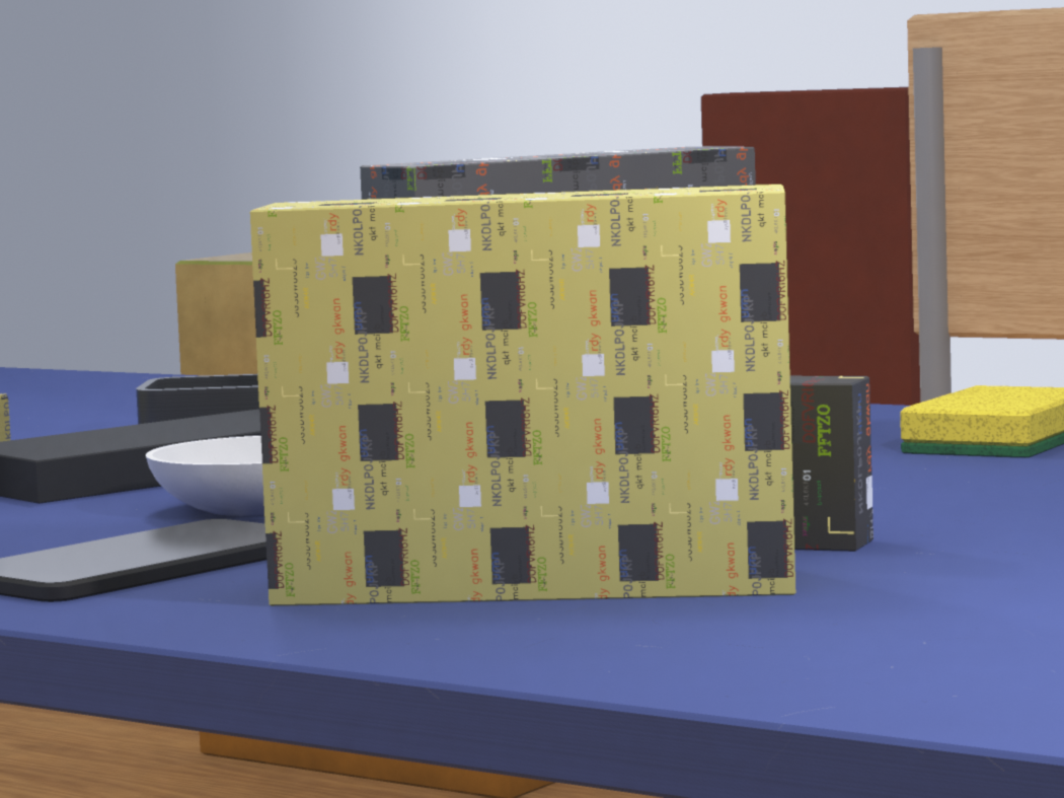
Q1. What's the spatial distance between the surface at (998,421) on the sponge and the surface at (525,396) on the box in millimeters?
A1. 439

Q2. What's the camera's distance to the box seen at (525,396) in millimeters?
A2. 1145

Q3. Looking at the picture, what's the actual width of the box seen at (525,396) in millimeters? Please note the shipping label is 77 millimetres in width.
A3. 211

